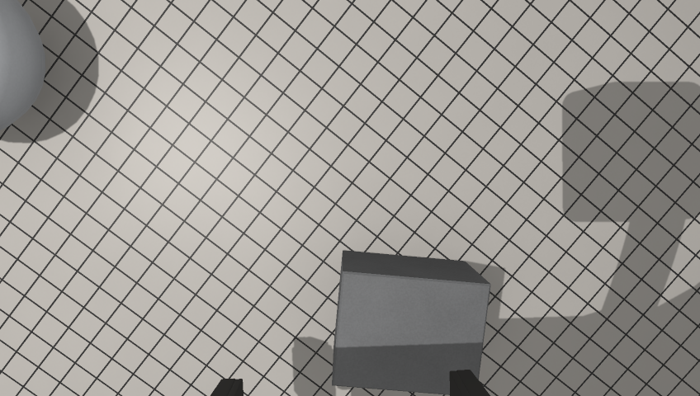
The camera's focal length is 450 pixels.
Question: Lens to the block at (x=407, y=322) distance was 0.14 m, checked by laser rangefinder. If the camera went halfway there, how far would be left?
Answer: 0.07 m.

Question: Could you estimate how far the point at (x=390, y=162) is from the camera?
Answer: ~0.17 m.

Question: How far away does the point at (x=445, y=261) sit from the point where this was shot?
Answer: ~0.17 m.

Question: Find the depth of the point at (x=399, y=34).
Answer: ~0.16 m.

